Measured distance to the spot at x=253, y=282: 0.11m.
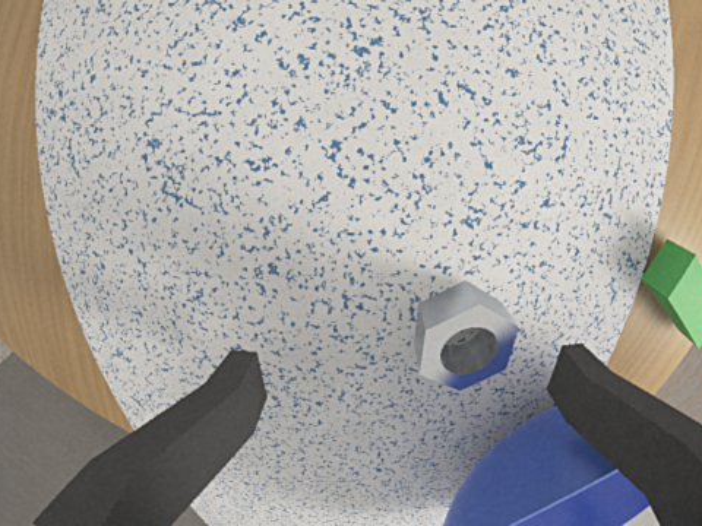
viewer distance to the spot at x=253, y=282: 0.11m
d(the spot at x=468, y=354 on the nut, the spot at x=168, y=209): 0.12m
